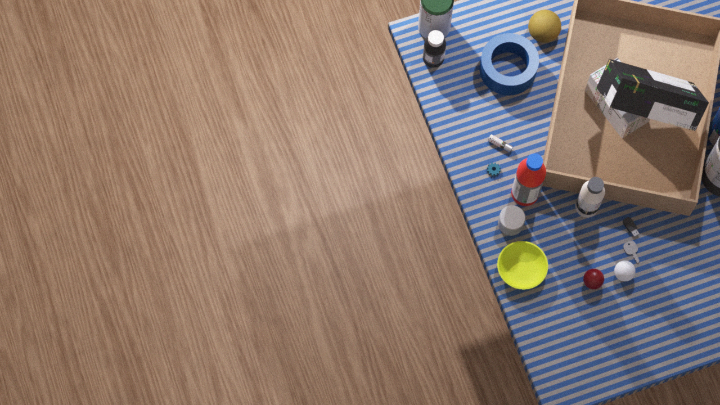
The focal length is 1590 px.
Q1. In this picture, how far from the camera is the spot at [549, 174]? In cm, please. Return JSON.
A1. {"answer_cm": 306}

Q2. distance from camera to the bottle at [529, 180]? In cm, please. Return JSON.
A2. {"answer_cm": 299}

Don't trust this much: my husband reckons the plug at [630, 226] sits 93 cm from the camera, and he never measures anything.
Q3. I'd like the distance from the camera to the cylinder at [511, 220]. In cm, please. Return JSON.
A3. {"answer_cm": 306}

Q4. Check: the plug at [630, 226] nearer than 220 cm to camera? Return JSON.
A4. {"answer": false}

